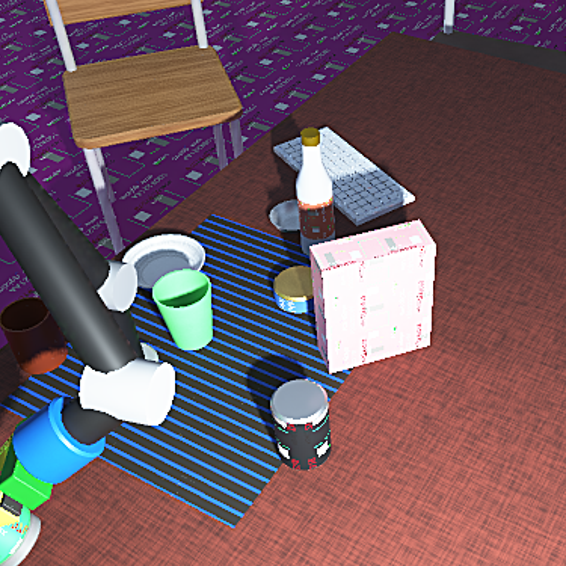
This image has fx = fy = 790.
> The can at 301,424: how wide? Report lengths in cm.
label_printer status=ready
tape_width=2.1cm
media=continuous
6.7
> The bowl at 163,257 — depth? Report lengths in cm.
138.2
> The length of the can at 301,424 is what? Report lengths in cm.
12.3
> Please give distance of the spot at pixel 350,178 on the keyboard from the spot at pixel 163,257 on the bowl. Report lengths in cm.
38.8
